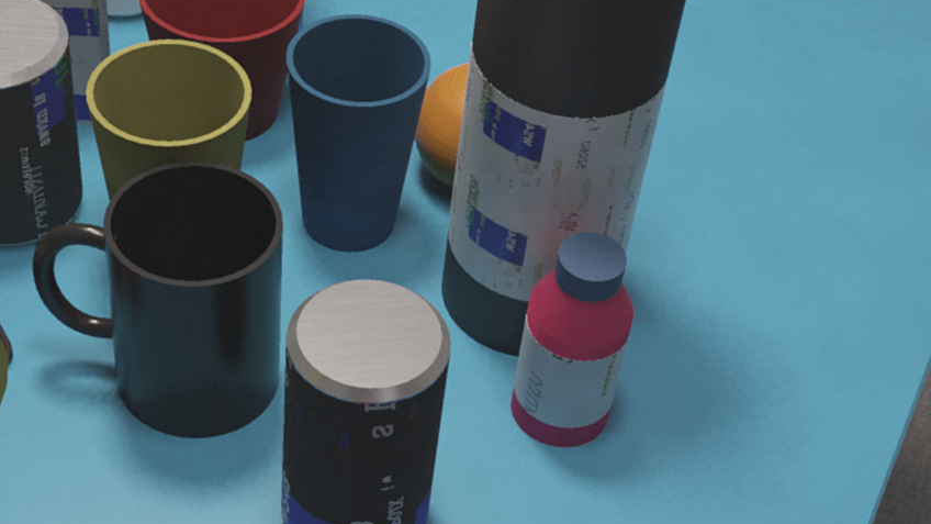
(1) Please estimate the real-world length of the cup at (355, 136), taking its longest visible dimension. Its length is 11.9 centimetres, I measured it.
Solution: 11.9 centimetres
